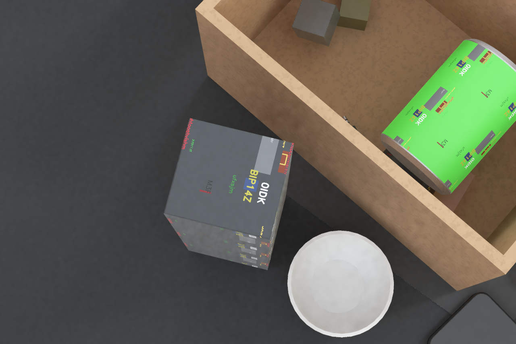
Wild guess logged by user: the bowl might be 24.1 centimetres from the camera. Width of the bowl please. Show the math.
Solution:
Distance ≈ 80.6 cm
Opposite edges: (303, 246), (378, 321)
Span in the image = √((378 - 303)² + (321 - 246)²) = 106 px
Focal length ≈ 940 px
True span = distance · span in the image / focal length = 80.6 · 106 / 940 = 9.1 cm
